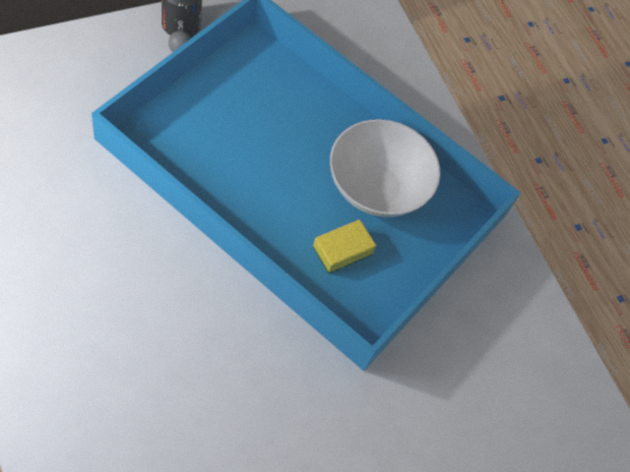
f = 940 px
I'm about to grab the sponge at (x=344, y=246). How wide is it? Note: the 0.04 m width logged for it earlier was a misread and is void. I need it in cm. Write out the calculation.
Distance ~ 152.6 cm
Edges: (337, 229), (352, 263)
Size in pixels = sqrt((352 - 337)**2 + (263 - 229)**2) = 37 px
Actual size = distance * size in pixels / focal length = 152.6 * 37 / 940 = 6.0 cm
